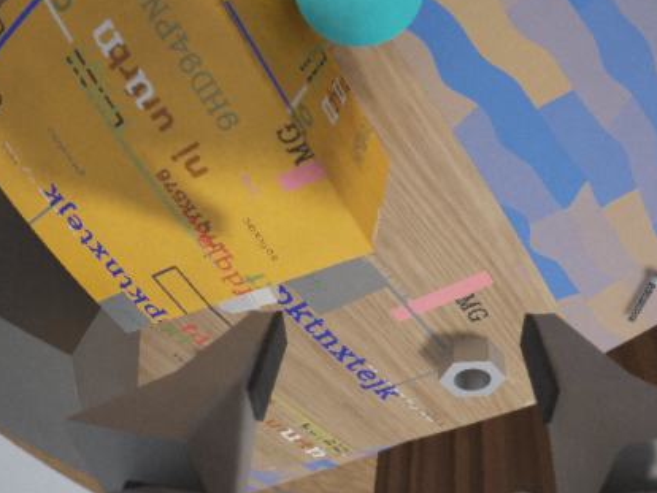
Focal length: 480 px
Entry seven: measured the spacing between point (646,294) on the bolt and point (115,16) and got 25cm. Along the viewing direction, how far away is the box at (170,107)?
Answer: 12.9cm.
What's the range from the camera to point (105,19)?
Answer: 11.5cm.
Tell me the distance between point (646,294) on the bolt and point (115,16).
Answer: 25cm.
